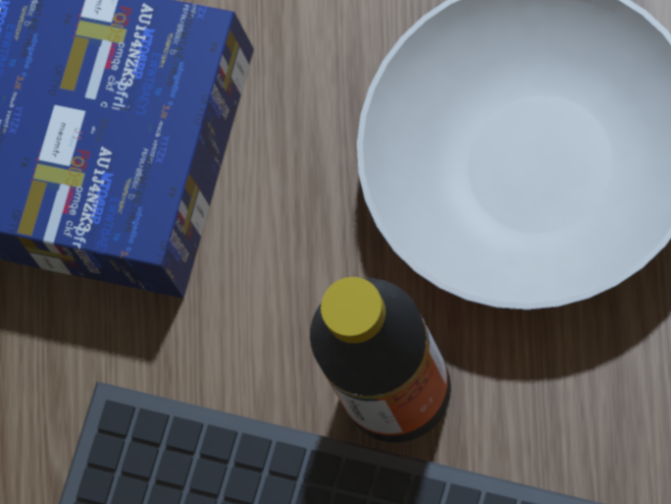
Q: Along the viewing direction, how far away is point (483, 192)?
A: 2.16m.
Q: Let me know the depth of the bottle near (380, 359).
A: 2.02m.
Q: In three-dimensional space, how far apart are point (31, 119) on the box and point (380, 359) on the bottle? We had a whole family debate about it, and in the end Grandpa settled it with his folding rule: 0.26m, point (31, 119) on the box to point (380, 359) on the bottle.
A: 0.26m.
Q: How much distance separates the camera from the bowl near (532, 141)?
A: 2.17m.
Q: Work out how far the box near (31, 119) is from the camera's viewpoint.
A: 2.16m.
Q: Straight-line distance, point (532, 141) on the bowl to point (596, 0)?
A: 0.08m.
